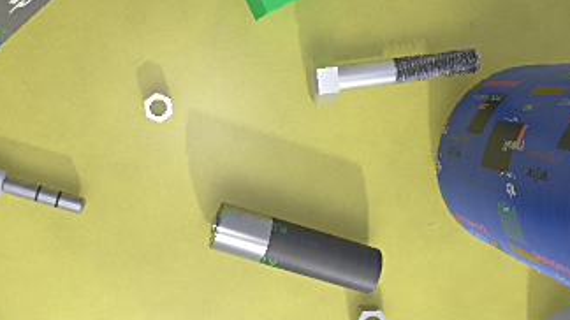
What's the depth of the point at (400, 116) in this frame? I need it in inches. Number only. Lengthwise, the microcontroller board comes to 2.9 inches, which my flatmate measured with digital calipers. 9
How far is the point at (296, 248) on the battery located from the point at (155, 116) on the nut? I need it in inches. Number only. 3
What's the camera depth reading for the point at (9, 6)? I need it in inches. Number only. 7
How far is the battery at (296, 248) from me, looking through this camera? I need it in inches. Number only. 9
